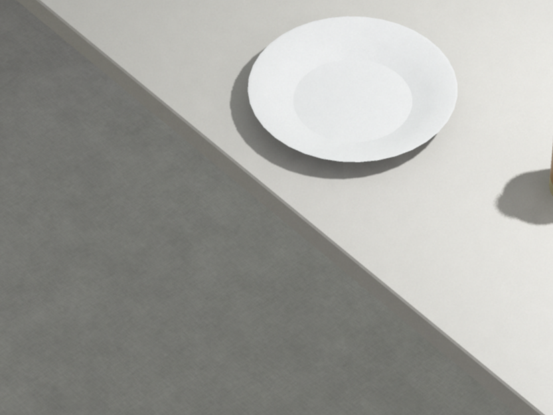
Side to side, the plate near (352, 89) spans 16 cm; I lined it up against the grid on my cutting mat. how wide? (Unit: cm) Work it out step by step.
Real size: about 16.0 cm (as stated)
There's nothing to calculate: the width is 16.0 cm.
